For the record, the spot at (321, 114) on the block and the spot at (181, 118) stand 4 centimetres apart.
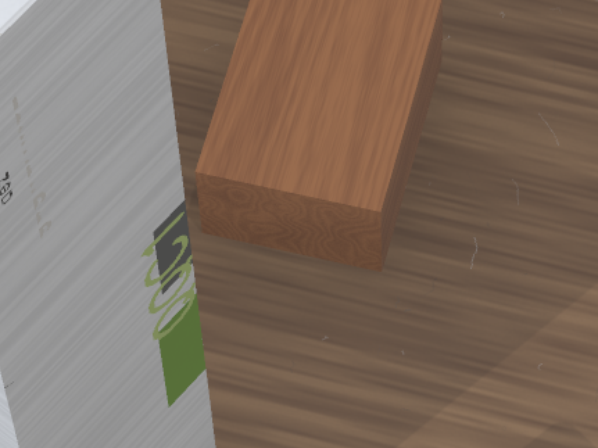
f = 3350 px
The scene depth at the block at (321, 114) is 64.1 centimetres.
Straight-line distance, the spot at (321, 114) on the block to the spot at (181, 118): 4 centimetres.
